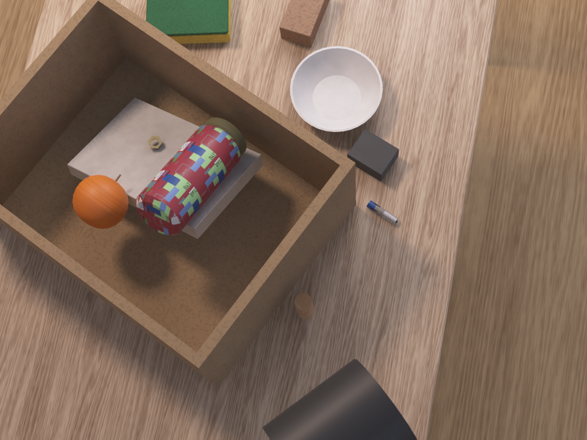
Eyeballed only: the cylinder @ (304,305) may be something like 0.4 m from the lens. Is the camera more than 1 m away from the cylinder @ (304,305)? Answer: yes
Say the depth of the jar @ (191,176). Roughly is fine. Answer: approximately 1.3 m
